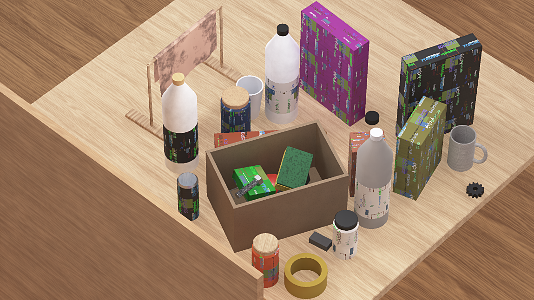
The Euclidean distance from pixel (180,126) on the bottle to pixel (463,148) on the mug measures 2.4 feet.
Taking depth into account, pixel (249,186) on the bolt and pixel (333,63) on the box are 1.4 feet apart.
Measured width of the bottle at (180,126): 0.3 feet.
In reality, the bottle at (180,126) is 0.3 feet wide.
